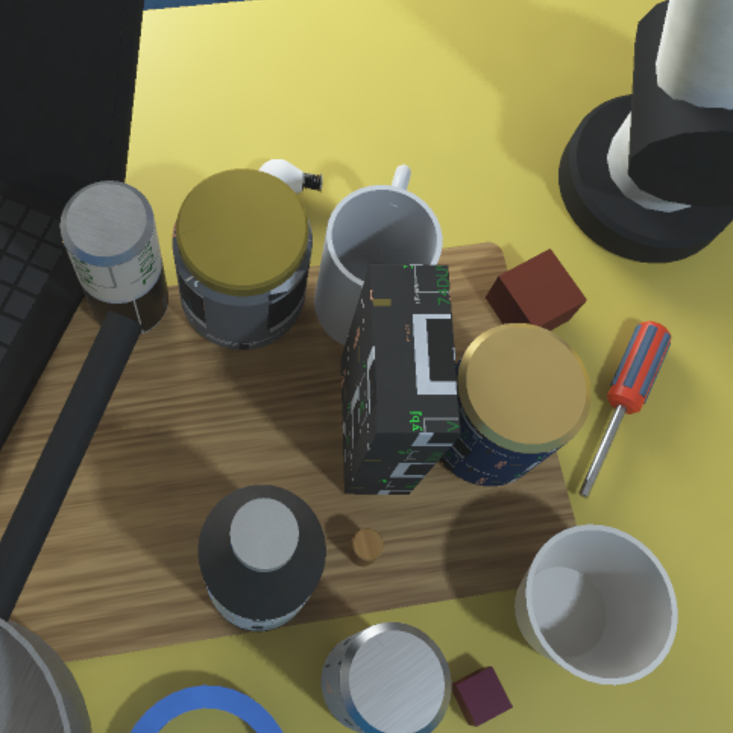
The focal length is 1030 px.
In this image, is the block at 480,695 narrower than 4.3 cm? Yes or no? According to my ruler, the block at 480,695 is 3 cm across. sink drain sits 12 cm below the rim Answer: yes
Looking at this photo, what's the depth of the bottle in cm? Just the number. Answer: 49.9
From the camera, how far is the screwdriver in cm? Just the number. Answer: 73.6
